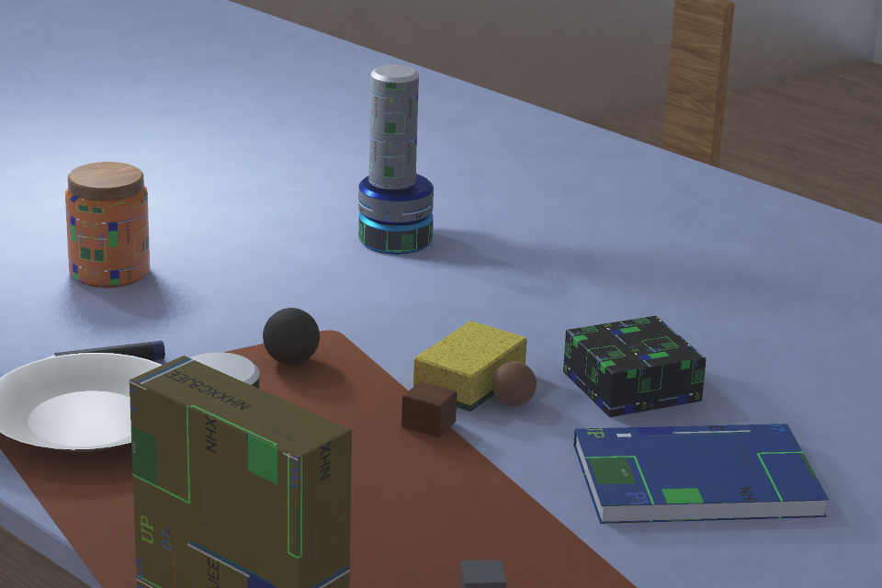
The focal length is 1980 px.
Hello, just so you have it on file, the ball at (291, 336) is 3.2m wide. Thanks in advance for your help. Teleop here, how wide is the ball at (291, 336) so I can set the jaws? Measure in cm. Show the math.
3.2m can't be right, so I'll go by the picture.
Distance ≈ 195.2 cm
Endpoints: (271, 356), (311, 316)
Size in the image = √((311 - 271)² + (356 - 316)²) = 57 px
Actual size = distance × size in the image / focal length = 195.2 × 57 / 1980 = 5.6 cm
